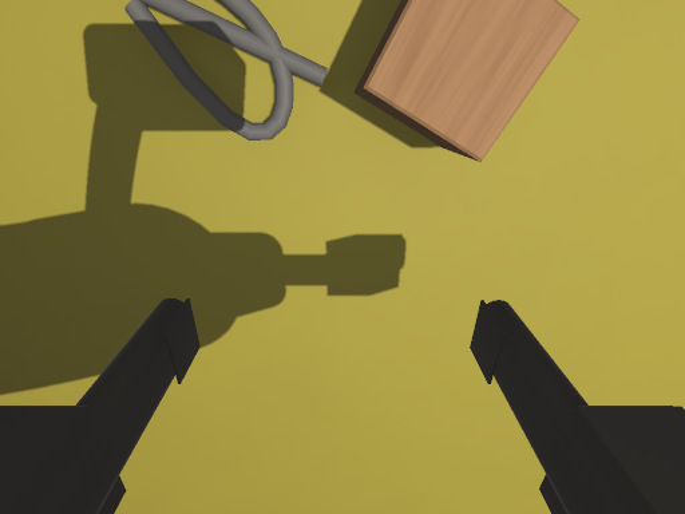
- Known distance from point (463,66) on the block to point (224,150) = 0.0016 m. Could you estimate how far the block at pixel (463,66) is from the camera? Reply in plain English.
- About 0.092 m from the camera.
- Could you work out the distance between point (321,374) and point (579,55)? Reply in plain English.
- My estimate is 0.182 m.
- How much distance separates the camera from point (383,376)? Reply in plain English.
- I'd estimate 0.189 m.
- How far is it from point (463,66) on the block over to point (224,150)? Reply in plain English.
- Roughly 0.093 m. The 0.0016 m figure must have the wrong number or unit.
